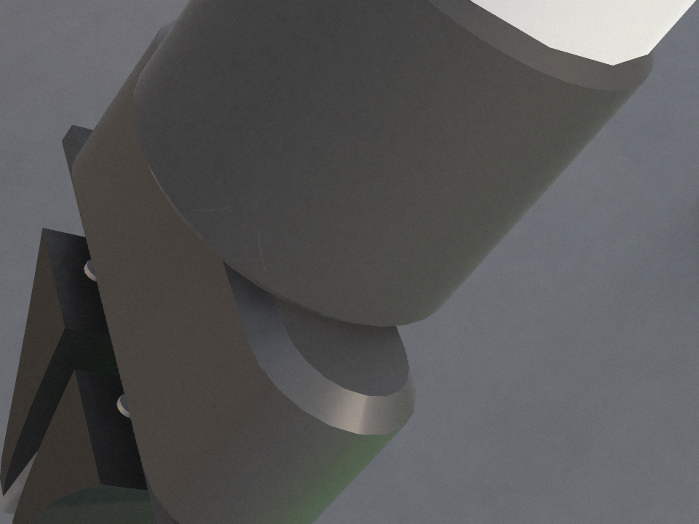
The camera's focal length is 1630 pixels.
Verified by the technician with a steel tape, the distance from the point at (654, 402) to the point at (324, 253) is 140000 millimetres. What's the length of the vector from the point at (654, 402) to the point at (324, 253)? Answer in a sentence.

140000 millimetres can't be right. It looks like about 1703 millimetres.

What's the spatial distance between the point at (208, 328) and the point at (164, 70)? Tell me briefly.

Roughly 44 millimetres in a straight line.

